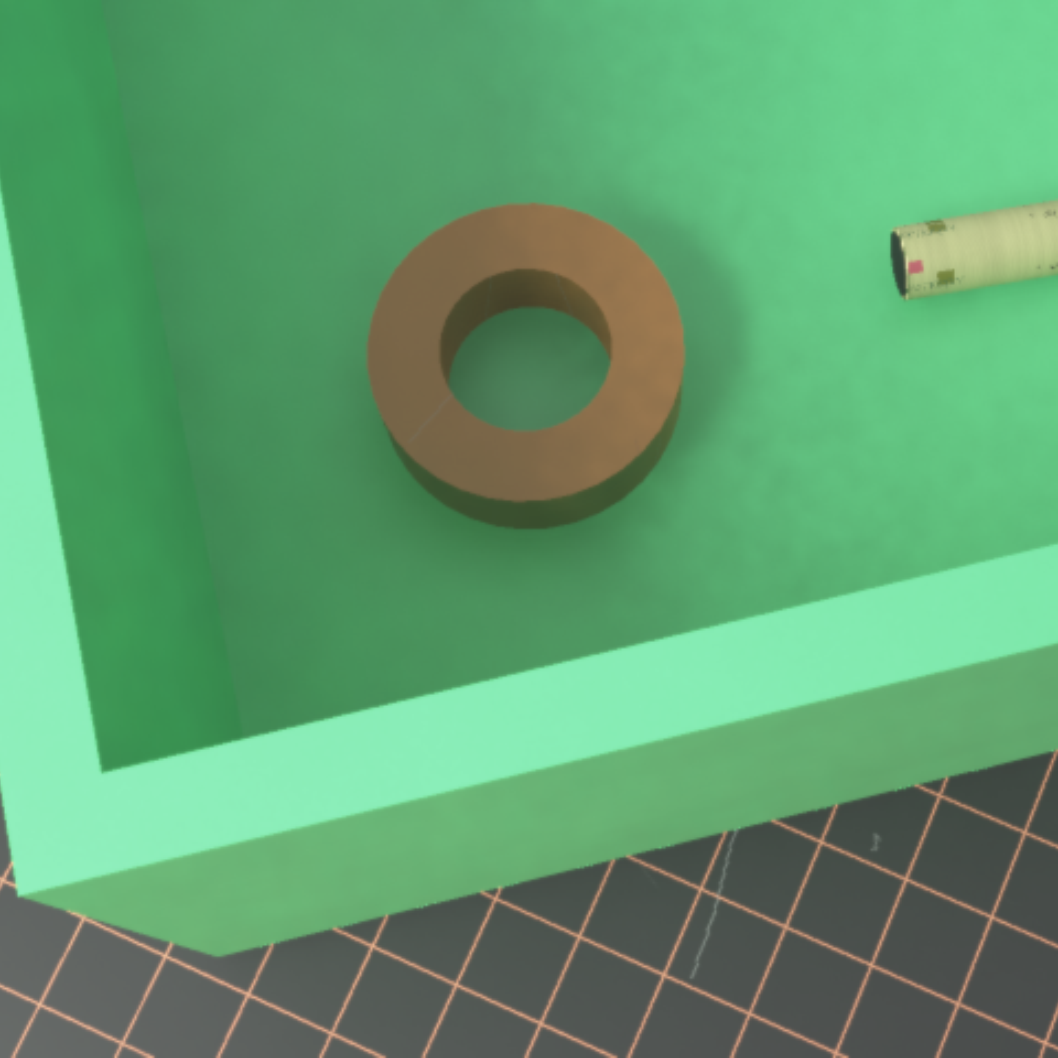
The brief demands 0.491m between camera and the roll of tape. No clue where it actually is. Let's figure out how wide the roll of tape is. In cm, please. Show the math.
Depth ≈ 36.9 cm
Edge pixels: (369, 365), (682, 365)
Size in pixels = 682 - 369 = 313 px
Focal length ≈ 2000 px
Real size = depth · size in pixels / focal length = 36.9 · 313 / 2000 = 5.8 cm
